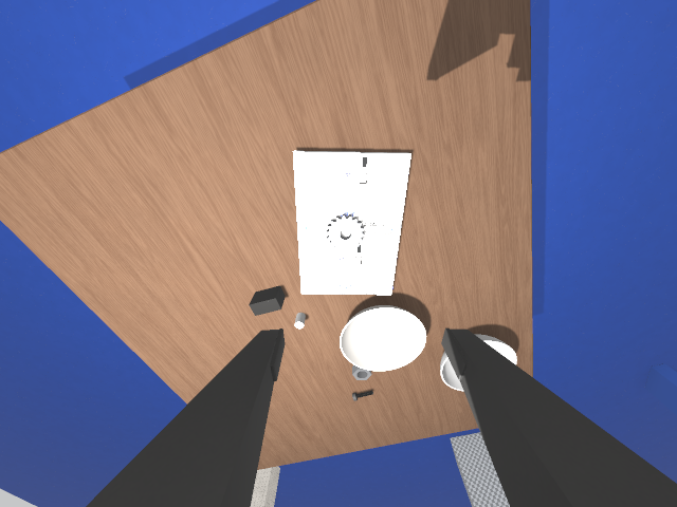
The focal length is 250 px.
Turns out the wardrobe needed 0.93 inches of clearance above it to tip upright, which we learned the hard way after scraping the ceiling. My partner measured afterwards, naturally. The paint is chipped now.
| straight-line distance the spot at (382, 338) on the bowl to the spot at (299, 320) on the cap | 6.1 inches. |
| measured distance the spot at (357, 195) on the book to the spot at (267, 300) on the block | 8 inches. |
